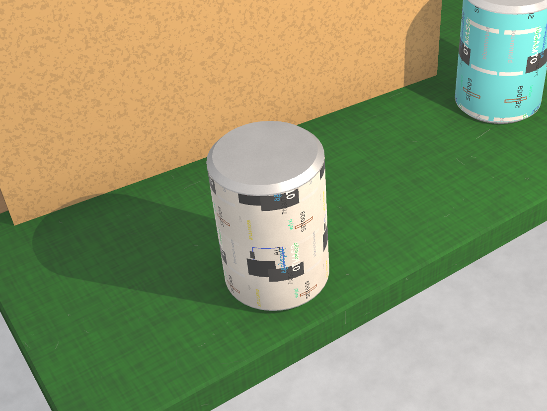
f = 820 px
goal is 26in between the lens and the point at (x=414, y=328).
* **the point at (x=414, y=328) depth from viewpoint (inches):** 61
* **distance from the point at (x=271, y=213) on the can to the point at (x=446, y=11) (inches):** 18
